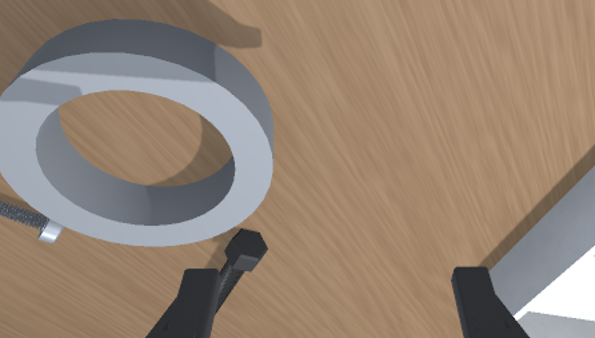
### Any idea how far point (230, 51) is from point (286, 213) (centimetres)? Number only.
10.3

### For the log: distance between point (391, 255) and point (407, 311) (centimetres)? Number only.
7.1

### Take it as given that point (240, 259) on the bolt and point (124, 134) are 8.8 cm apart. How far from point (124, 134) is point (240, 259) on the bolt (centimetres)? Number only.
8.8

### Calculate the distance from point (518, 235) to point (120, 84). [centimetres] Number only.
23.9

